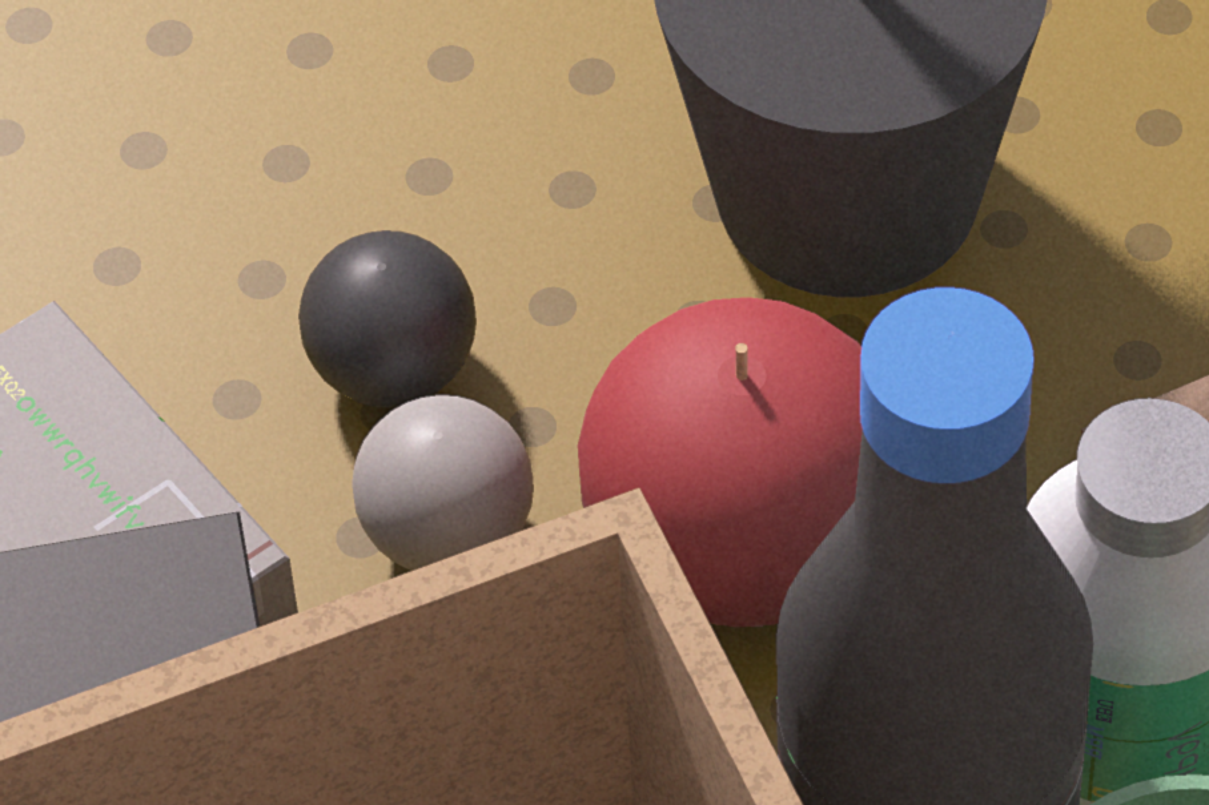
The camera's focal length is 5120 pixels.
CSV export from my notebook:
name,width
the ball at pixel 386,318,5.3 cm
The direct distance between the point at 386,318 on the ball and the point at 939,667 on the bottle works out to 32.5 cm.
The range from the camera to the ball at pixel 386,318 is 152.8 cm.
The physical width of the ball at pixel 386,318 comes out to 5.3 cm.
